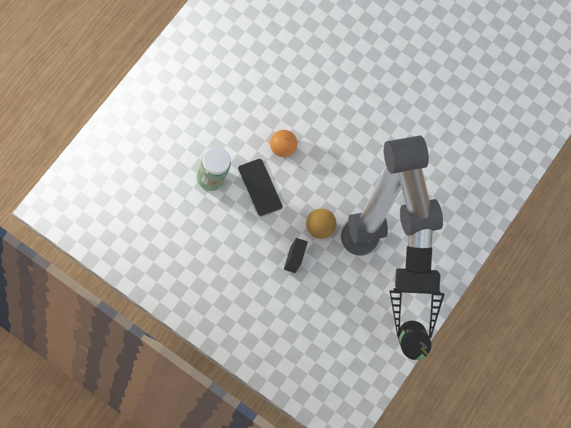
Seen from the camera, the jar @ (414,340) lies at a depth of 3.39 metres.
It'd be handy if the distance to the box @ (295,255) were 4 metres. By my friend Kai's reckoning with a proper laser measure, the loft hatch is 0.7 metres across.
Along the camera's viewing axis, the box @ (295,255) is 3.65 metres out.
